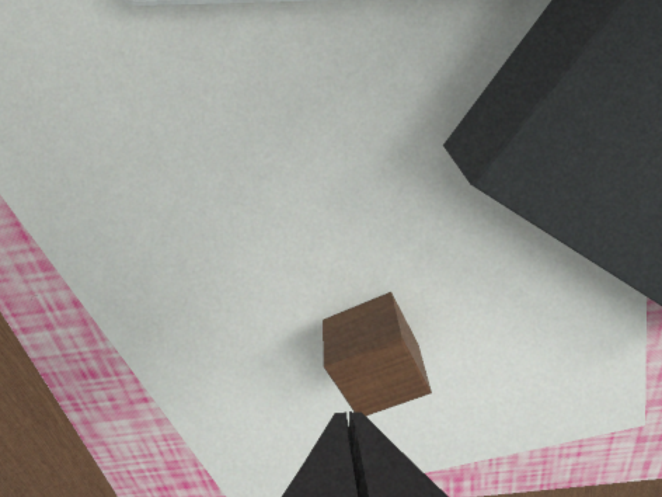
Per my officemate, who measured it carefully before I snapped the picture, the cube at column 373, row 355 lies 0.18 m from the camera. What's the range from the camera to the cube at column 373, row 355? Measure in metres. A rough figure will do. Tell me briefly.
0.18 m.
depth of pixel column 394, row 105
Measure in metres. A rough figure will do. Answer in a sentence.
The camera is 0.17 m from pixel column 394, row 105.
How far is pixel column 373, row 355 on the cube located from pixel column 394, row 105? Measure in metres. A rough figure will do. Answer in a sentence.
I get 0.09 m.
